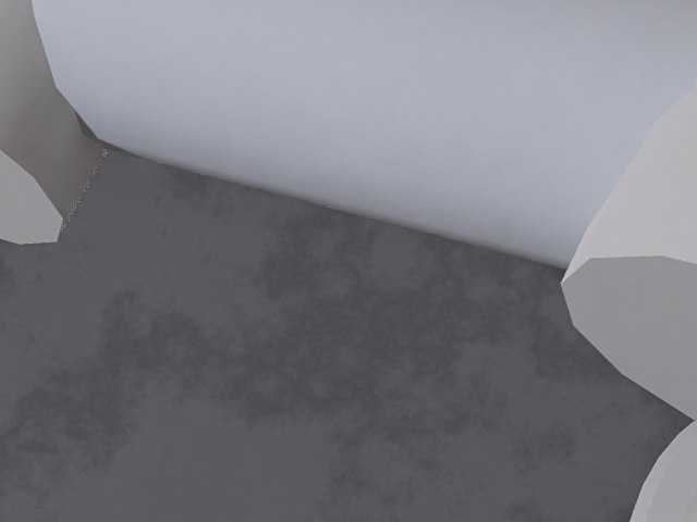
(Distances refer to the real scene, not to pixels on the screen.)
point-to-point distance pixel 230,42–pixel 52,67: 1.7 in
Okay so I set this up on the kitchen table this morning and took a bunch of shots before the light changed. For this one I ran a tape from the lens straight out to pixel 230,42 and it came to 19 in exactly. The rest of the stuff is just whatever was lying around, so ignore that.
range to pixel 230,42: 19 in
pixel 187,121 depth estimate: 19.5 in
